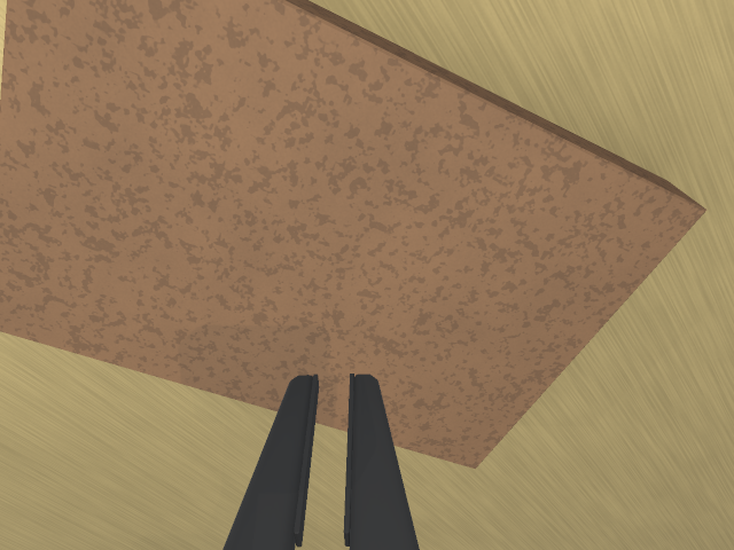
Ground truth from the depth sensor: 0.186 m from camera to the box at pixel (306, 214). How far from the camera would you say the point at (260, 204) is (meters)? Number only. 0.183
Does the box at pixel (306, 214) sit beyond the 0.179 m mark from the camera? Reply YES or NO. YES
